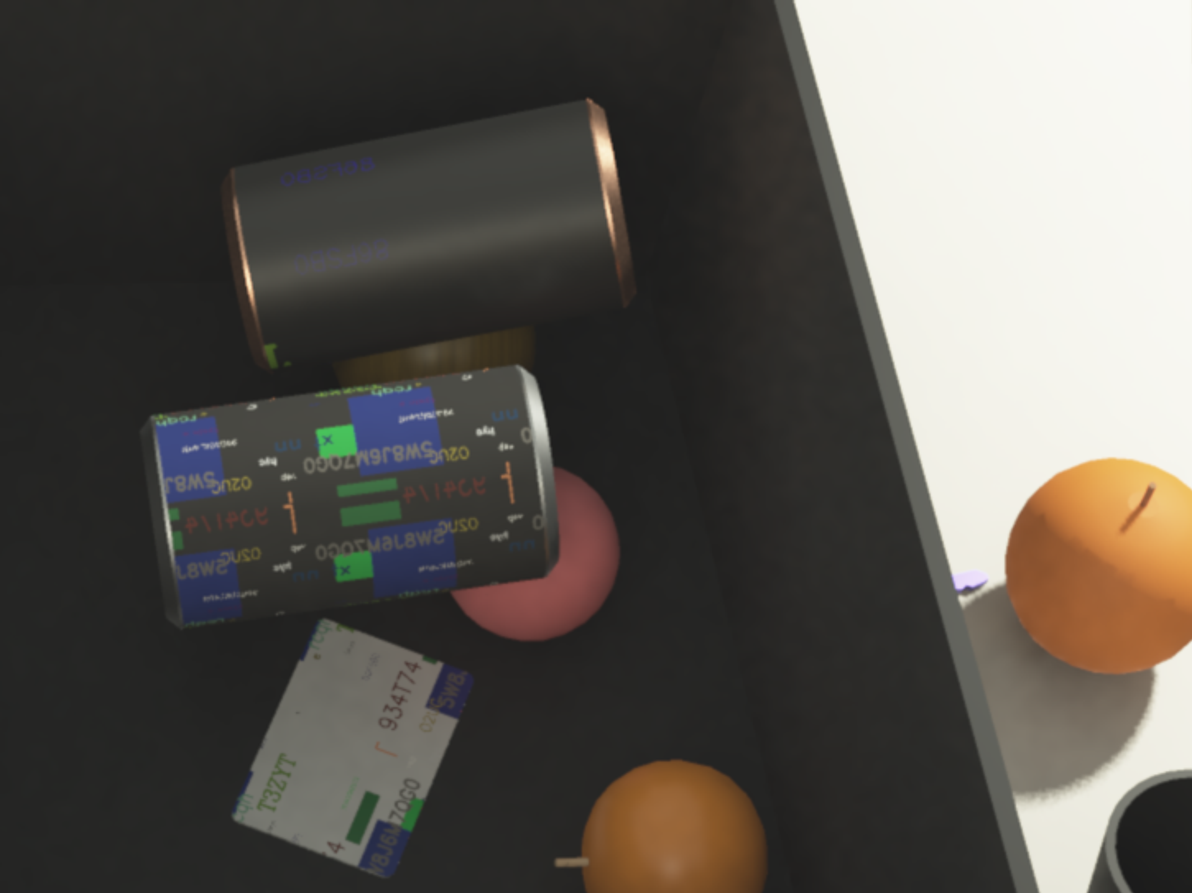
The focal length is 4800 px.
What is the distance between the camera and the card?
~152cm.

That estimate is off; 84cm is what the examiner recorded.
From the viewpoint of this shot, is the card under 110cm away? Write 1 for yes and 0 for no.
1

